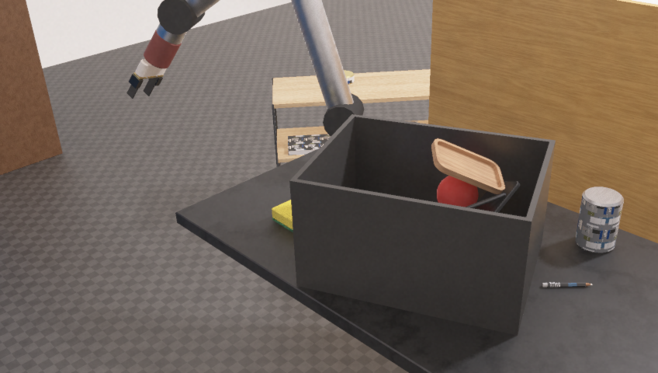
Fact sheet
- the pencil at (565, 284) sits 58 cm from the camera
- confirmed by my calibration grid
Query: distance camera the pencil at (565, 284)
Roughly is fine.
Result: 58 cm.
